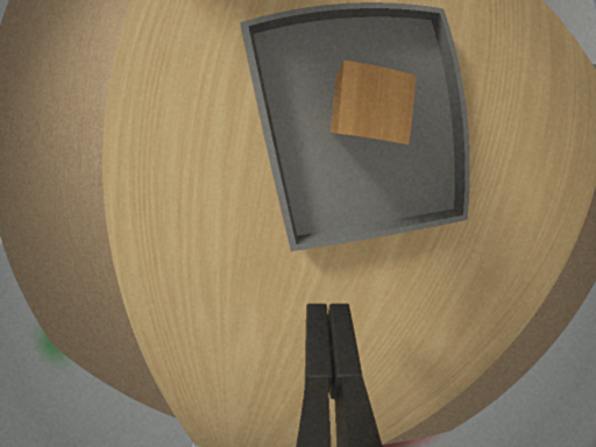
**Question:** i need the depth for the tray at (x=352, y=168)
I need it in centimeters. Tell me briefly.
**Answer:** Around 12.9 centimeters.

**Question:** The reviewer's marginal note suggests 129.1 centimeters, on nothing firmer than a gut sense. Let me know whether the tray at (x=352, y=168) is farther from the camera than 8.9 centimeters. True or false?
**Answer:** true

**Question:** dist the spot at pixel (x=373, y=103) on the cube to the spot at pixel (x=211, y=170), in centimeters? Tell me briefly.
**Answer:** Approximately 10.1 centimeters.

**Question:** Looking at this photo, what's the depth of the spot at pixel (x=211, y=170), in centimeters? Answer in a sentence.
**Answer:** It's roughly 13.6 centimeters from the lens.

